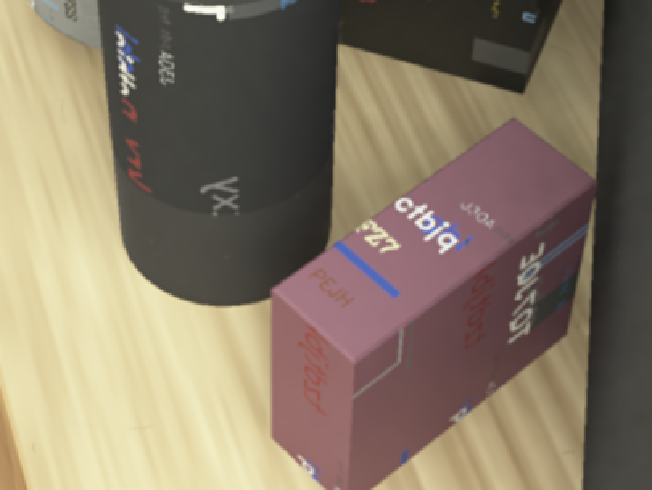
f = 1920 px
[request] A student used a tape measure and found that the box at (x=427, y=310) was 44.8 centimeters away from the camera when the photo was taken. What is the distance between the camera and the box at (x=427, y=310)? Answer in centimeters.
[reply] 44.8 centimeters
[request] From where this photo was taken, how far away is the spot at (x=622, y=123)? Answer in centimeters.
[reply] about 49.1 centimeters
